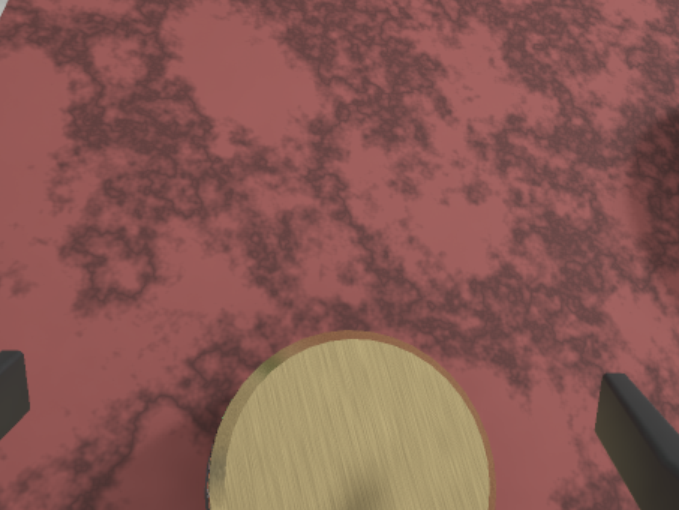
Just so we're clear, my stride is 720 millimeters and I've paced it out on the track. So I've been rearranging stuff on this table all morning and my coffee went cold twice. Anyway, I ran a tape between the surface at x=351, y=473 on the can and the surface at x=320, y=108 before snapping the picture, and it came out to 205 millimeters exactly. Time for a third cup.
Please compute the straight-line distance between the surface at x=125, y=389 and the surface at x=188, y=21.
209 millimeters
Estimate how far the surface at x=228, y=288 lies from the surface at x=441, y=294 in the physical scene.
109 millimeters
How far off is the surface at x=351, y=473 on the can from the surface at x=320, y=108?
205 millimeters
